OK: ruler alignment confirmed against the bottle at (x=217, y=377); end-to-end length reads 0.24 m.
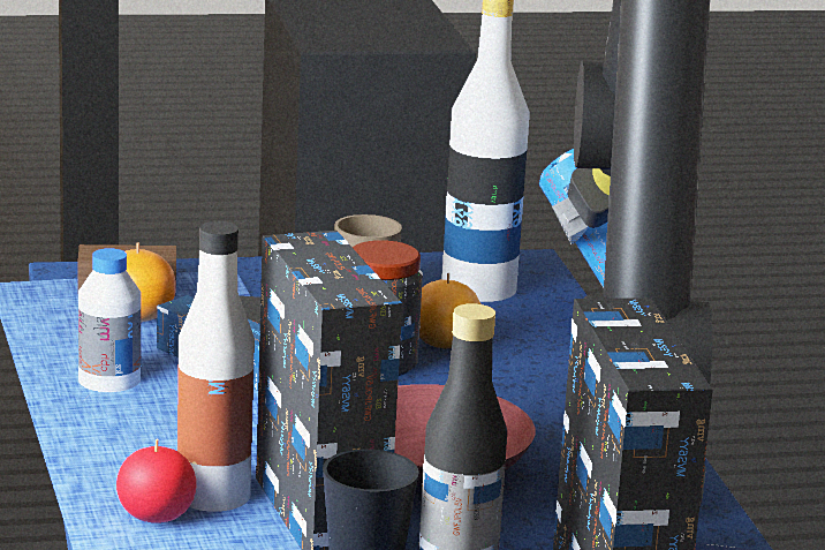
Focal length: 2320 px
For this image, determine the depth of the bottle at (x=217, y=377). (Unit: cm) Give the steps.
True span = 24.0 cm (as stated)
Edges: (212, 511), (219, 222)
Apparent span = sqrt((219 - 212)^2 + (511 - 222)^2) = 289 px
Distance = focal length * true span / apparent span = 2320 * 24.0 / 289 = 192.7 cm
